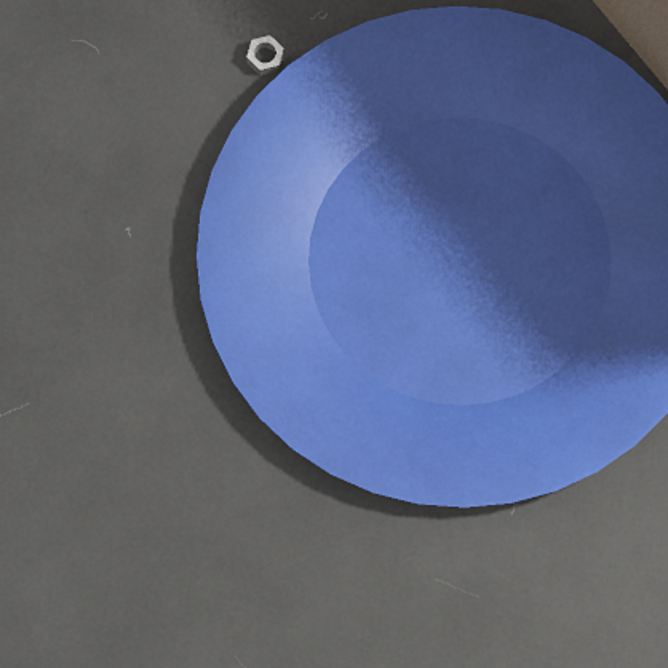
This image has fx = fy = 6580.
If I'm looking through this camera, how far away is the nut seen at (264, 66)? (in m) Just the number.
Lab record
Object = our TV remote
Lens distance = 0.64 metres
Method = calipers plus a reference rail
3.18
